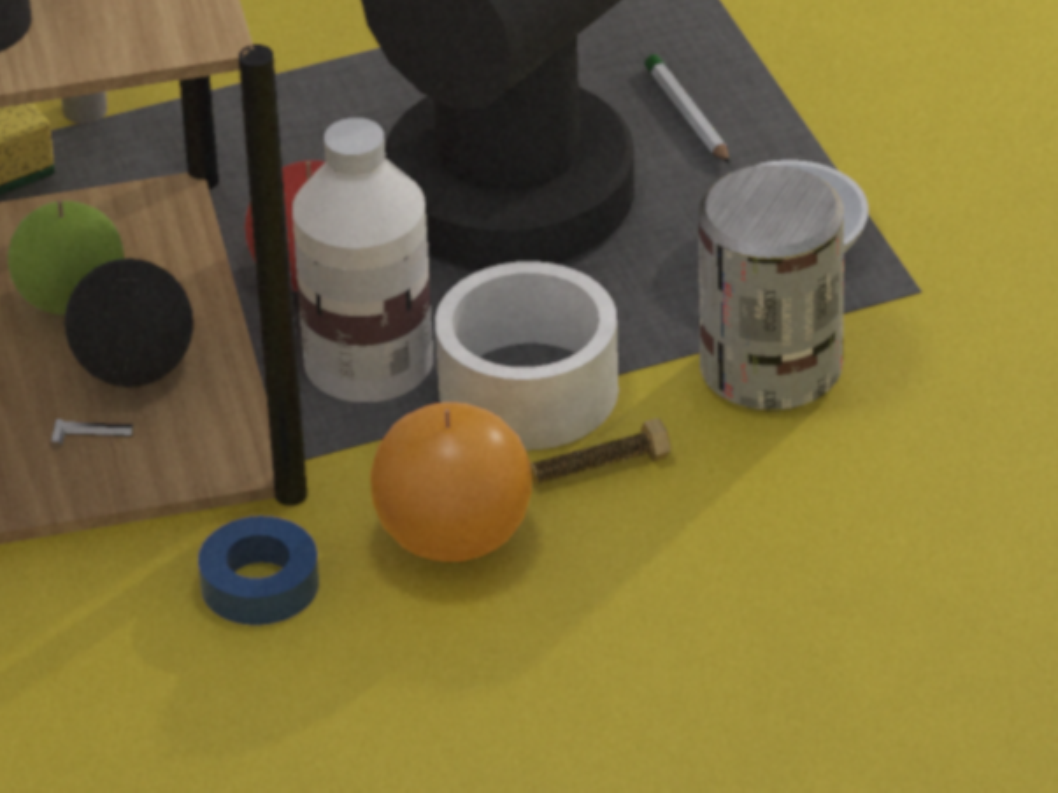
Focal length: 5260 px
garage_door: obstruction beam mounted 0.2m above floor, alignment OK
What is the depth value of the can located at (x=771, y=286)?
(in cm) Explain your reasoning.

True span ≈ 12.6 cm
Opposite edges: (771, 165), (771, 409)
Span in pixels = 409 - 165 = 244 px
Distance = focal length × true span / span in pixels = 5260 × 12.6 / 244 = 271.6 cm
